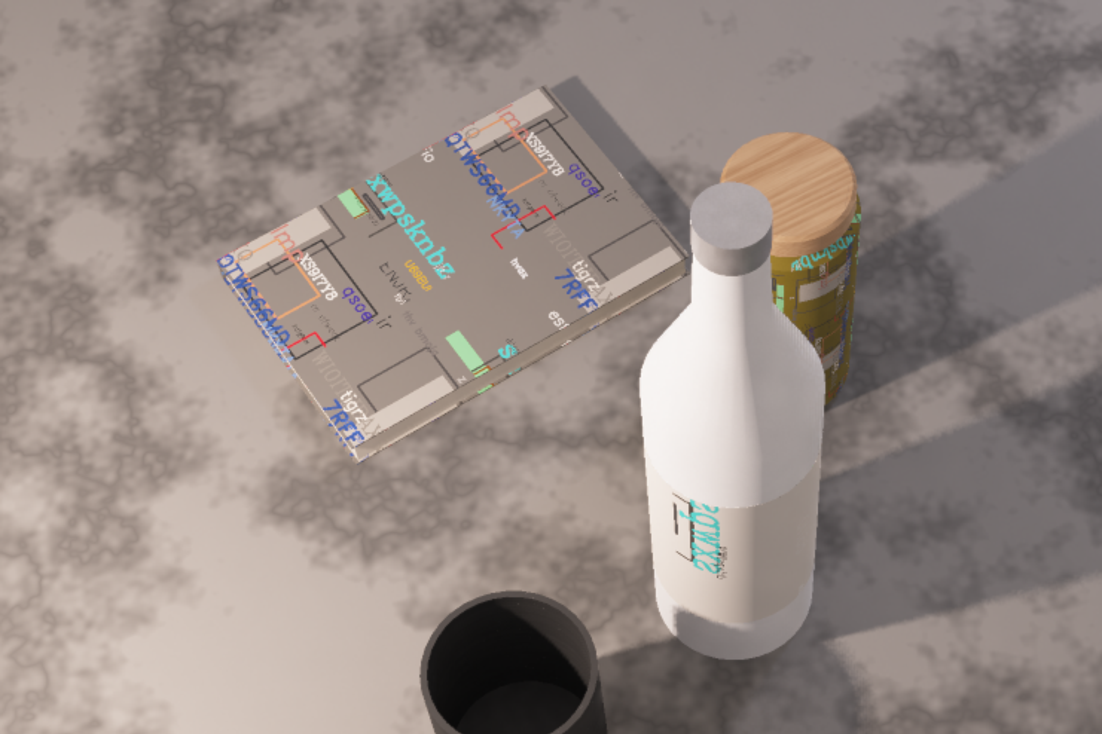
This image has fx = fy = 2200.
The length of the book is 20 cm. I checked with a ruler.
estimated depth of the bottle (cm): 86.3
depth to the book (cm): 111.3
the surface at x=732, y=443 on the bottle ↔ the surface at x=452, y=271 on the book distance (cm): 30.7
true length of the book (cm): 20
